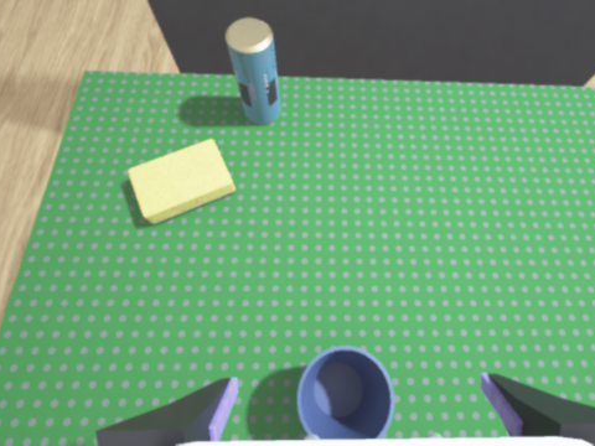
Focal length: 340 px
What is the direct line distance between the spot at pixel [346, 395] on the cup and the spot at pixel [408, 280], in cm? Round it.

I'd say 15 centimetres.

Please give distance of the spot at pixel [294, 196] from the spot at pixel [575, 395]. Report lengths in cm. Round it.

41 centimetres

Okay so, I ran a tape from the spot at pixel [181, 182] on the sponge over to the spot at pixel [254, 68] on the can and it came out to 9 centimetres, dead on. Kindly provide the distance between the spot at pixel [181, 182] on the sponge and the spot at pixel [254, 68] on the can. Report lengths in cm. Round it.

Straight line: 9 centimetres.

